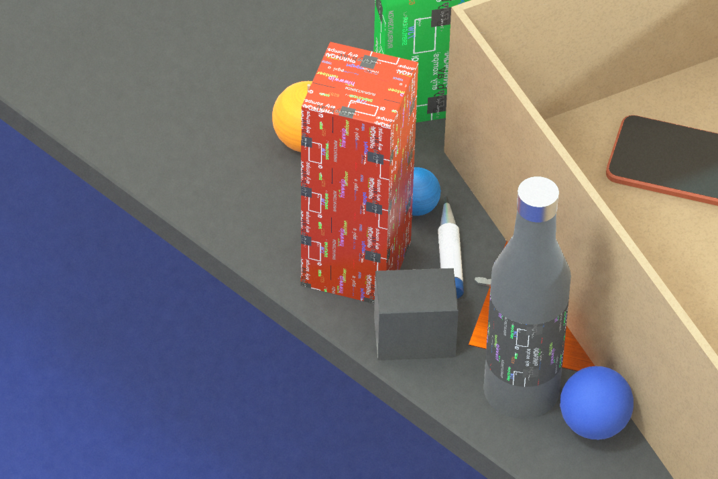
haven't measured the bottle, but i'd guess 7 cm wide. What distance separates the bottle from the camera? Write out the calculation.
Actual size ≈ 5.9 cm
Edge pixels: (490, 294), (568, 300)
Size in the image = √((568 − 490)² + (300 − 294)²) = 78 px
Focal length ≈ 3220 px
Distance = focal length × actual size ÷ size in the image = 3220 × 5.9 ÷ 78 = 243.6 cm
